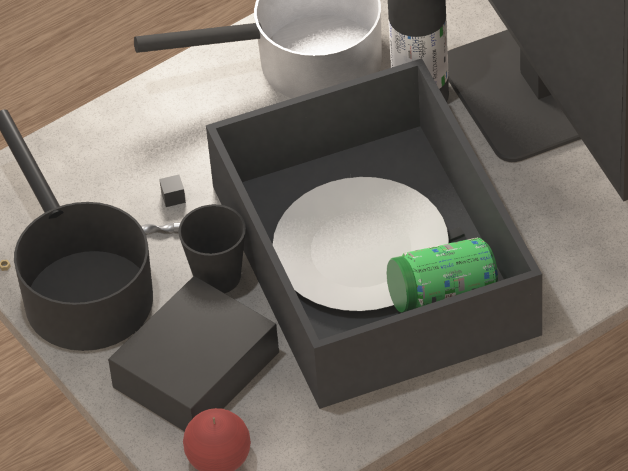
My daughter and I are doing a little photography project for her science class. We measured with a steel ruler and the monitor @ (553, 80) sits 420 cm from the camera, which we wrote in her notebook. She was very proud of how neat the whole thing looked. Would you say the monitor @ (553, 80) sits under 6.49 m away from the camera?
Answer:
yes
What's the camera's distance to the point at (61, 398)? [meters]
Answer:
4.89
